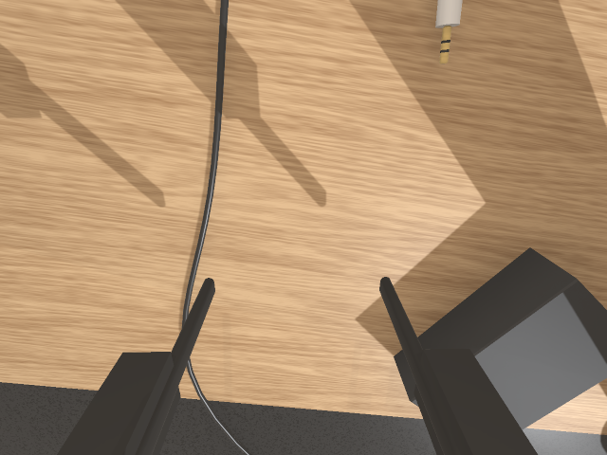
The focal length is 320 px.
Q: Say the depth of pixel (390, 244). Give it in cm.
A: ~17.6cm
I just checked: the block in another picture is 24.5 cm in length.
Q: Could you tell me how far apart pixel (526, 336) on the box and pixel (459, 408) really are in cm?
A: ~10.8cm
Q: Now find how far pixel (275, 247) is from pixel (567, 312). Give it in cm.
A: ~14.8cm
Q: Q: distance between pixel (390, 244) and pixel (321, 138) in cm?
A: ~6.9cm
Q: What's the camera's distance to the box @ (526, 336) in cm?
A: ~16cm
